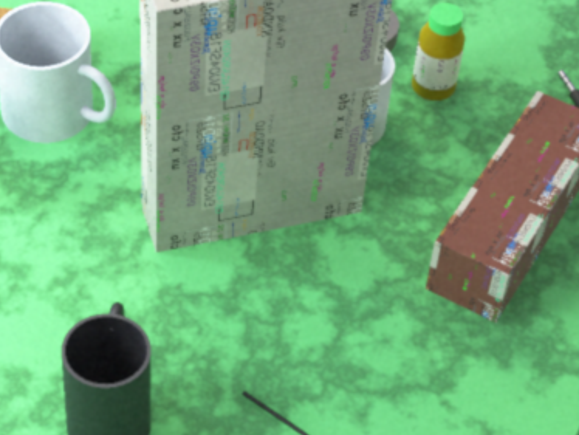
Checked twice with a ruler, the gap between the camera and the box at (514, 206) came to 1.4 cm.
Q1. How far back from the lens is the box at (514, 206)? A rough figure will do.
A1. Roughly 1.4 m. The 1.4 cm figure must have the wrong number or unit.

